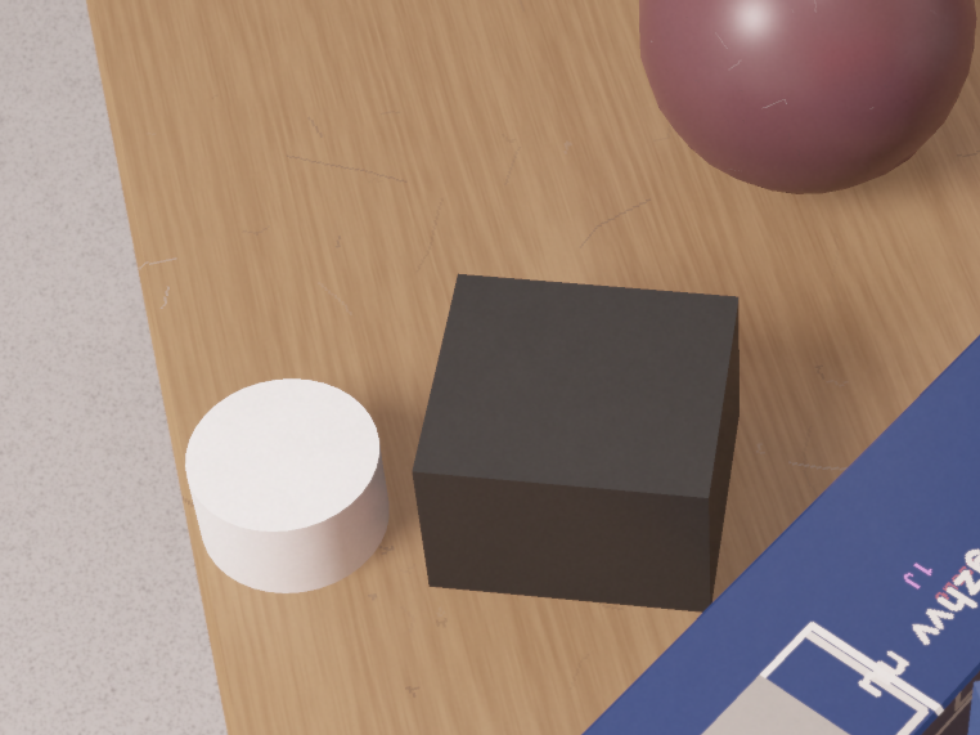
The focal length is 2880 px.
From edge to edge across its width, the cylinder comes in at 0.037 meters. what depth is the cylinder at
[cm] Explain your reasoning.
Real size = 3.7 cm (from the question)
Endpoints: (194, 503), (382, 469)
Size in the image = sqrt((382 - 194)^2 + (503 - 469)^2) = 191 px
Distance = focal length * real size / size in the image = 2880 * 3.7 / 191 = 55.8 cm
